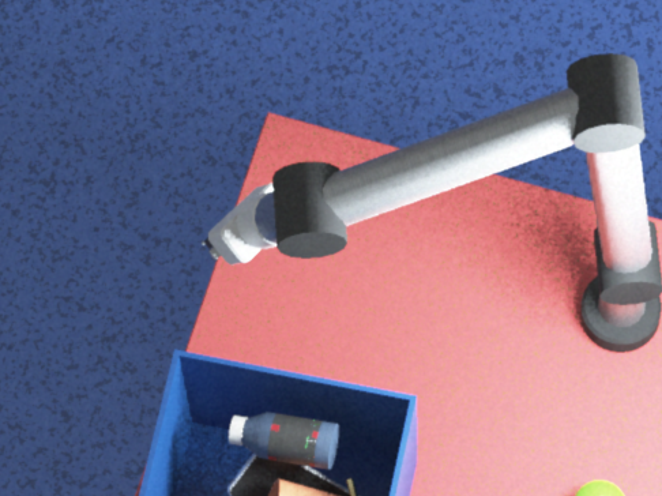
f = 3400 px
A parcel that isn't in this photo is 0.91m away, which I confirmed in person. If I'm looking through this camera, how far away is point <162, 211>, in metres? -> 4.68
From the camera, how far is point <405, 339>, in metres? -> 3.8
